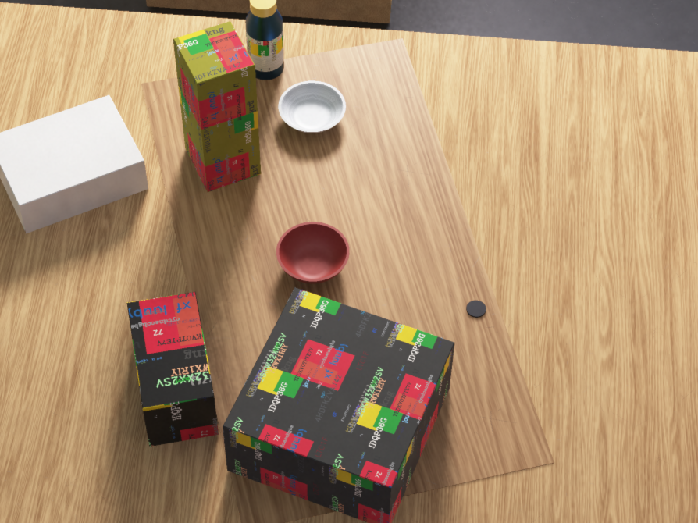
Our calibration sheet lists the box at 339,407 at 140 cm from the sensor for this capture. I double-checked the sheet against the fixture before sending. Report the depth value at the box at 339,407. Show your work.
Distance from the camera = 140.0 cm (as stated)
No estimate is needed, so the answer is 140.0 cm.
